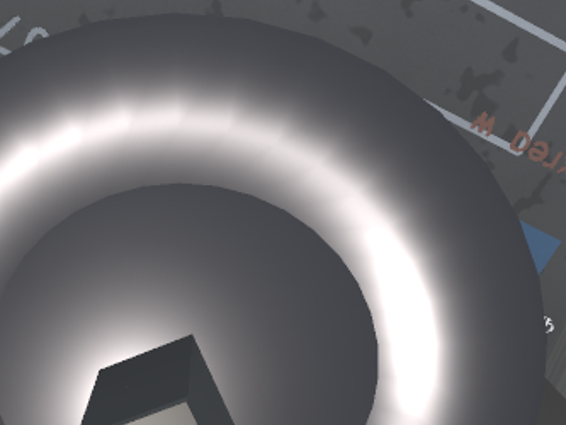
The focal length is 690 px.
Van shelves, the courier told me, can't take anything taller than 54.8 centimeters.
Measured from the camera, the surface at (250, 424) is 22.9 centimeters away.
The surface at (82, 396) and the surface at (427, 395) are 11.3 centimeters apart.
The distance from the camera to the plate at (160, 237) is 21.1 centimeters.
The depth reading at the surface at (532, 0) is 21 centimeters.
